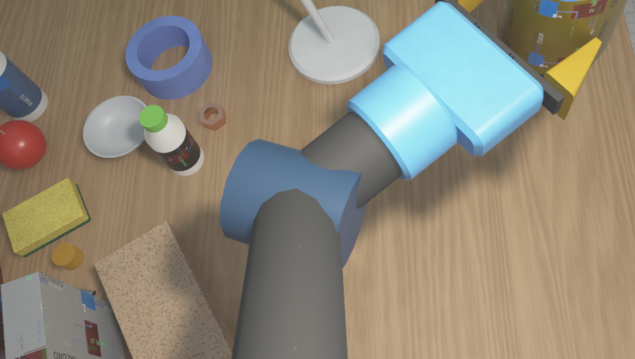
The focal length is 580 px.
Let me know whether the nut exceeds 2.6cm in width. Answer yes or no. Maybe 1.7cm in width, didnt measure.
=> yes
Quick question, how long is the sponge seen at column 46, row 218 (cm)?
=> approximately 10.2cm
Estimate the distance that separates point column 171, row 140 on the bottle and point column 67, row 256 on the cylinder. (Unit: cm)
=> approximately 19.8cm
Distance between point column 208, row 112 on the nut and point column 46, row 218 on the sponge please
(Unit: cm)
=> approximately 25cm
